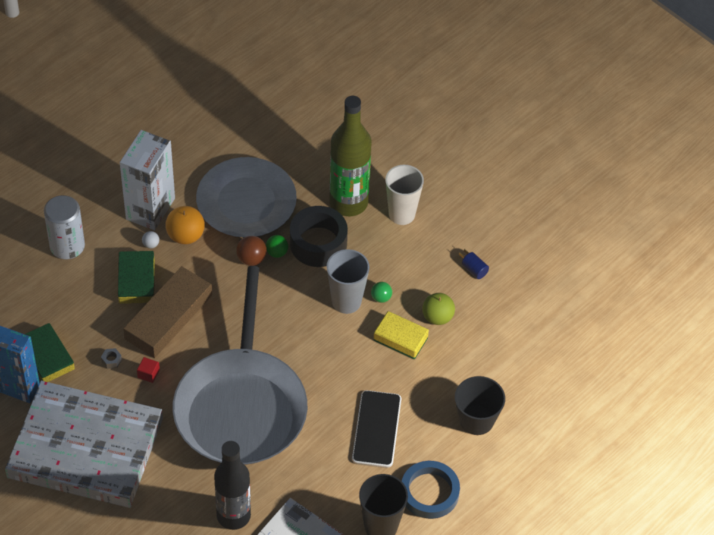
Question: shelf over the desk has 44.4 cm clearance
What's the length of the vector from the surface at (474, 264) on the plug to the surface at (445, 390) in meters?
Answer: 0.27 metres.

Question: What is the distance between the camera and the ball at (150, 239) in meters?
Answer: 3.82 metres.

